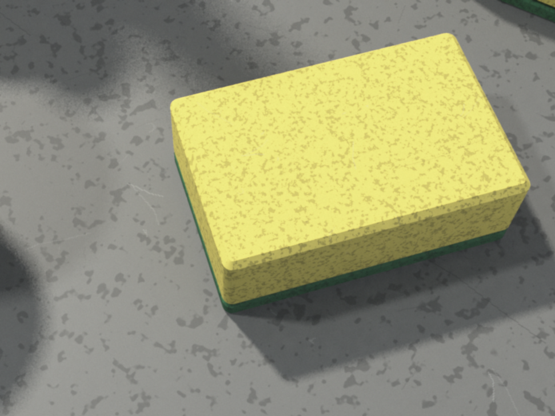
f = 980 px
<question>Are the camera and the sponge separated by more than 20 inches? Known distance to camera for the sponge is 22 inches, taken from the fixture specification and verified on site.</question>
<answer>yes</answer>
